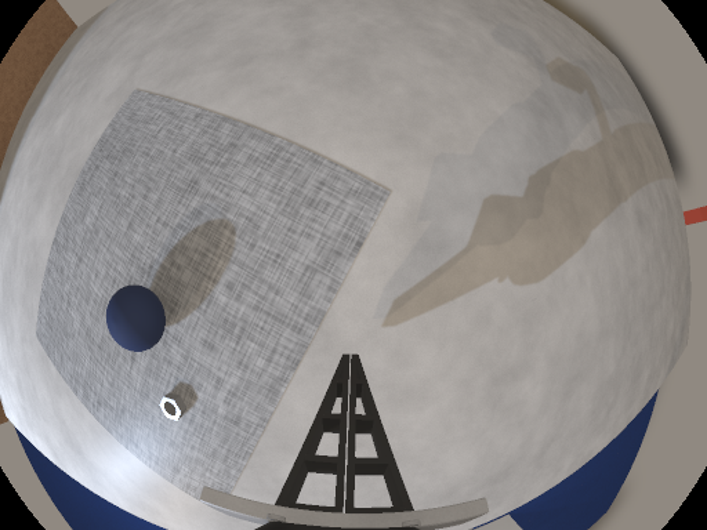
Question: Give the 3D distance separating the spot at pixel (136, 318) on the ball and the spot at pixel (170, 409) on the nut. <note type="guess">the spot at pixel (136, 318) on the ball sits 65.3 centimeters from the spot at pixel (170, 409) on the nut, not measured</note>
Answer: 7.5 centimeters or so.

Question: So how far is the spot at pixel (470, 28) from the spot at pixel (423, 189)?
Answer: Looks like 24.7 centimeters.

